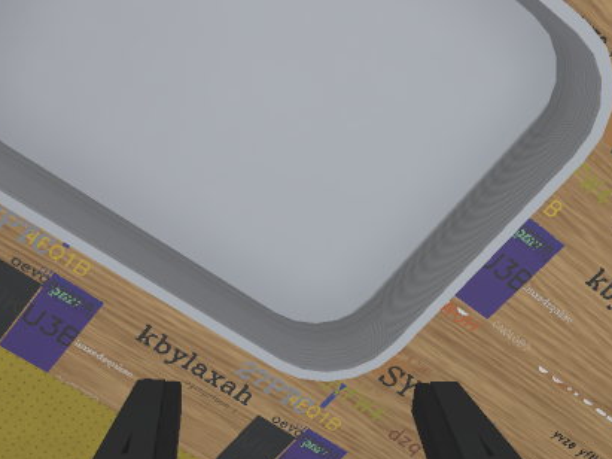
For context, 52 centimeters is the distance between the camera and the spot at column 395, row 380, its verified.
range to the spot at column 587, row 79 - 39 centimeters
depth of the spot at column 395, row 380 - 52 centimeters
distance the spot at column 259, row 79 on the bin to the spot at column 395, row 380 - 24 centimeters
